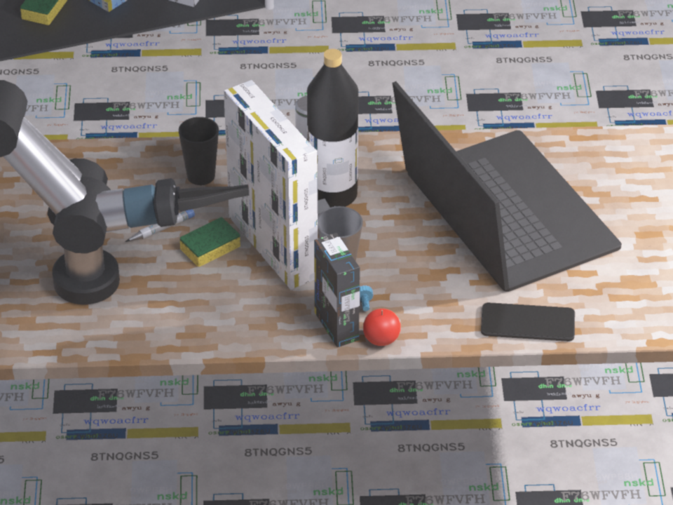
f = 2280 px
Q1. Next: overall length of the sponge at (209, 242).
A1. About 0.1 m

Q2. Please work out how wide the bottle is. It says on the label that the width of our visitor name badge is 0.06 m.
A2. About 0.09 m

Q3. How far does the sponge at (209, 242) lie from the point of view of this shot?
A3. About 3.9 m

